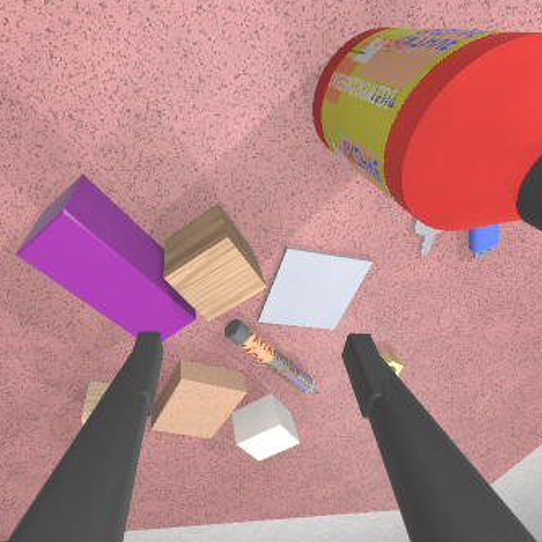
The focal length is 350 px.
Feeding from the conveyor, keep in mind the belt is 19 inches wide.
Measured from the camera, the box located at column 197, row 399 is 12 inches away.
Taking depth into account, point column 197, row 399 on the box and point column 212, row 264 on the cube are 6 inches apart.
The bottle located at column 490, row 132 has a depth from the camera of 5 inches.
